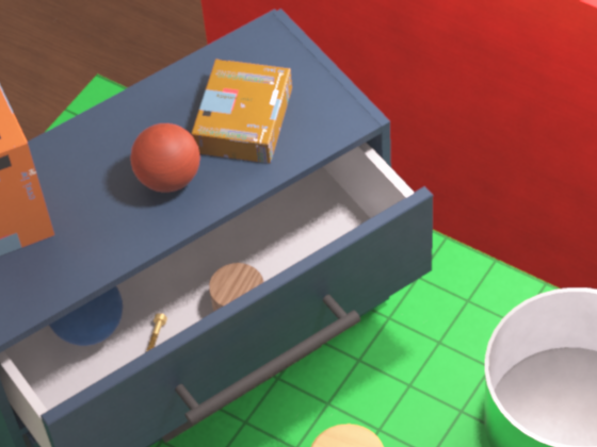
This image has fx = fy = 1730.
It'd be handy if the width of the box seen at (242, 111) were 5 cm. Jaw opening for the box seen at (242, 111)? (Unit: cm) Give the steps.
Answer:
Distance from the camera ≈ 146.1 cm
Edge pixels: (202, 99), (281, 121)
Size in the image = √((281 − 202)² + (121 − 99)²) = 82 px
Physical size = distance from the camera × size in the image ÷ focal length = 146.1 × 82 ÷ 1730 = 6.9 cm
